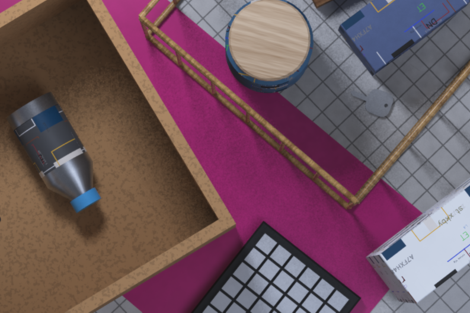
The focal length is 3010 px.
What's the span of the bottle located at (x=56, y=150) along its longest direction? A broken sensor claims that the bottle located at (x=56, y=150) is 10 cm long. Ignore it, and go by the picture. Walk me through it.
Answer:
Depth ≈ 310.3 cm
Endpoints: (27, 104), (89, 206)
Apparent size = √((89 − 27)² + (206 − 104)²) = 119 px
Actual size = depth × apparent size / focal length = 310.3 × 119 / 3010 = 12.3 cm
